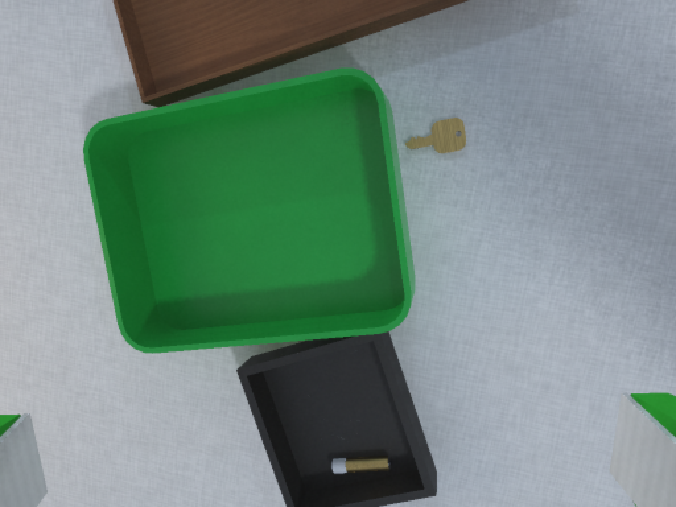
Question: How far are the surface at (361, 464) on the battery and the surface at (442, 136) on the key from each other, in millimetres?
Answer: ~247 mm

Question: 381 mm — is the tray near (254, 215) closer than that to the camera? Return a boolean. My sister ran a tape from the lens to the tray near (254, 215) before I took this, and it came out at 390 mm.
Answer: False.

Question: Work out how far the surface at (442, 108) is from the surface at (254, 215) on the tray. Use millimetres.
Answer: 165 mm

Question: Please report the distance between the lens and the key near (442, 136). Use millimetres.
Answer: Depth: 351 mm.

